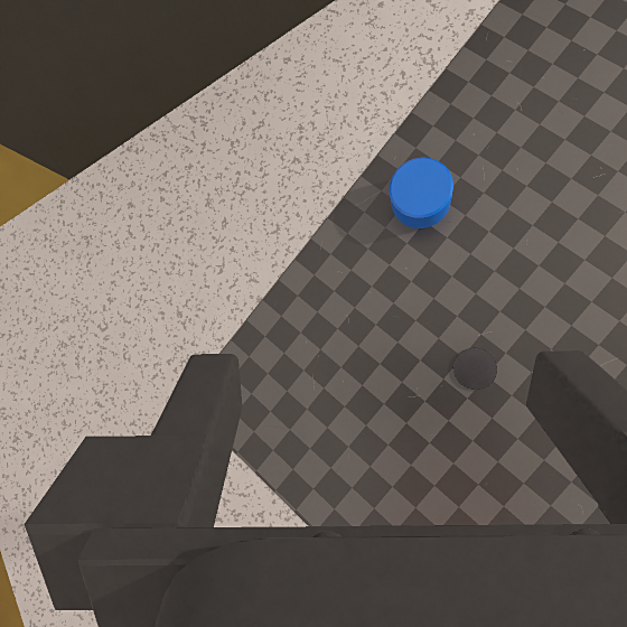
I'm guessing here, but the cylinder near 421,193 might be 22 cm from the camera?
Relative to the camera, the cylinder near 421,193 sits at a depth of 26 cm.
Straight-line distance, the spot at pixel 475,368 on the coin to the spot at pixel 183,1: 54 cm.
